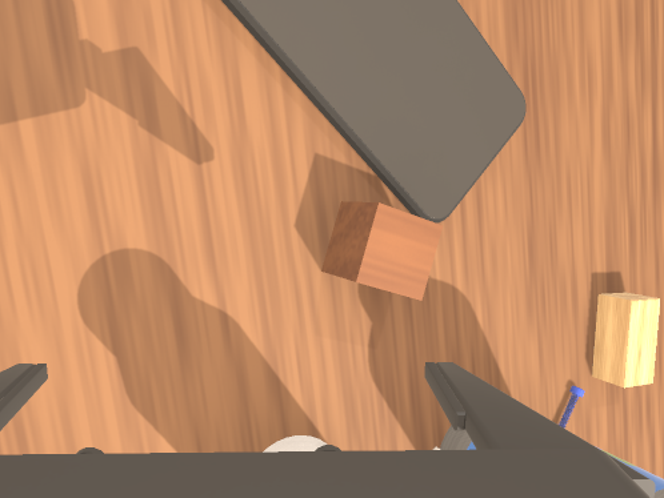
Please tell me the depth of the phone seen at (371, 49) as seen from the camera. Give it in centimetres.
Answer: 20.8
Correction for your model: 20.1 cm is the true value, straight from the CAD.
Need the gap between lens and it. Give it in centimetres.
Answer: 20.1
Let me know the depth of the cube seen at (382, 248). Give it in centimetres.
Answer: 18.8
